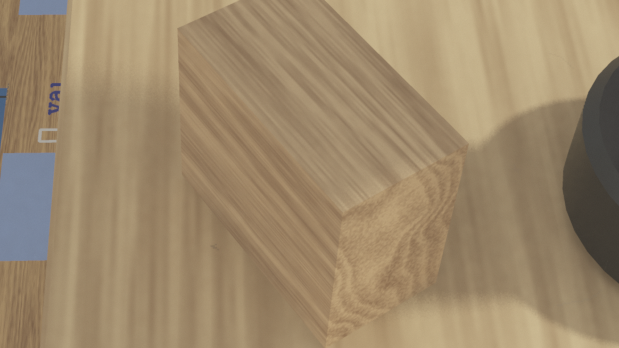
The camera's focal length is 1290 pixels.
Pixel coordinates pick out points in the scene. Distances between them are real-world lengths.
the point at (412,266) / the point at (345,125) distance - 5.1 centimetres.
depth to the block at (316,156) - 32.2 centimetres.
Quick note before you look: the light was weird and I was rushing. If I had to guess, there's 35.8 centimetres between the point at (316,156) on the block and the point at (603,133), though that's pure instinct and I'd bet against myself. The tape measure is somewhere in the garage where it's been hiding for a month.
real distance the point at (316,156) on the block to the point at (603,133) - 9.5 centimetres.
